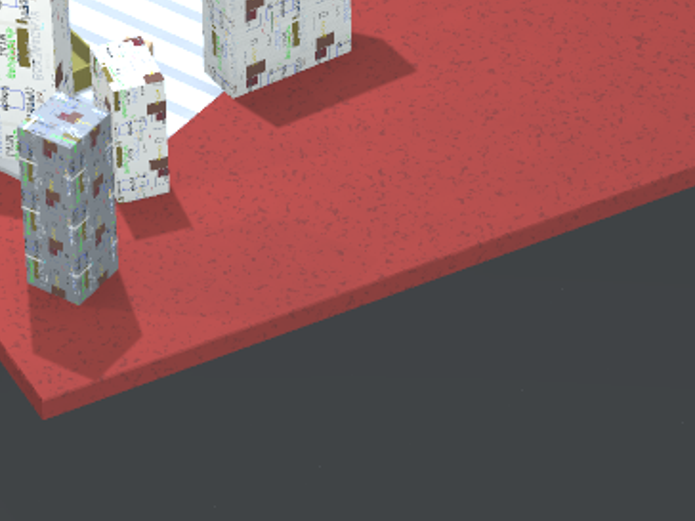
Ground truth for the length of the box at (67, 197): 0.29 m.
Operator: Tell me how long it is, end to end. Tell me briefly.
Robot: 0.29 m, as you mentioned.
